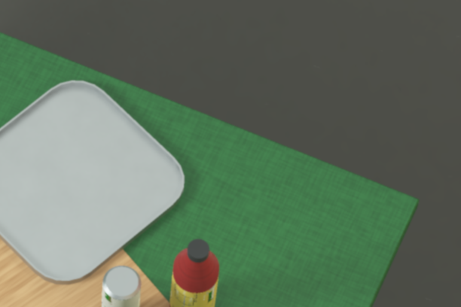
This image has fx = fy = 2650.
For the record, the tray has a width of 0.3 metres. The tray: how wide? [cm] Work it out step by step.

True size = 30.0 cm (given)
Answer: 30.0 cm
